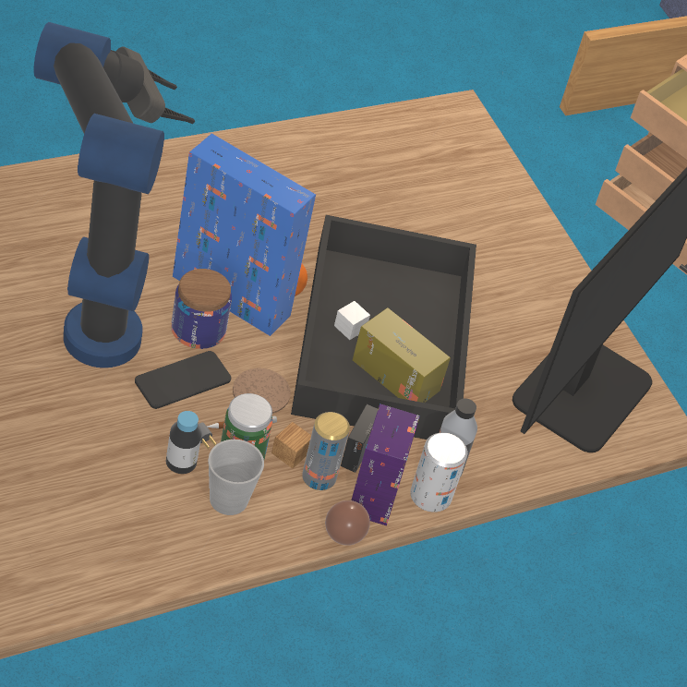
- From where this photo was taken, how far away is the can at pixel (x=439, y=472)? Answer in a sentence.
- The z-distance from the camera to the can at pixel (x=439, y=472) is 2.73 m.
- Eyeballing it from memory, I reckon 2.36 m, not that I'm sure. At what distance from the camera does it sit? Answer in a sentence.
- Seen from the camera, the can at pixel (x=439, y=472) lies at a depth of 2.73 m.
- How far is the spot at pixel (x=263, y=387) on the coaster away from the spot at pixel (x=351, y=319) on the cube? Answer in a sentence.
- A straight line from the spot at pixel (x=263, y=387) on the coaster to the spot at pixel (x=351, y=319) on the cube would be 0.19 m long.
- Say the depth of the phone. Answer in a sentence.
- Seen from the camera, the phone lies at a depth of 2.86 m.
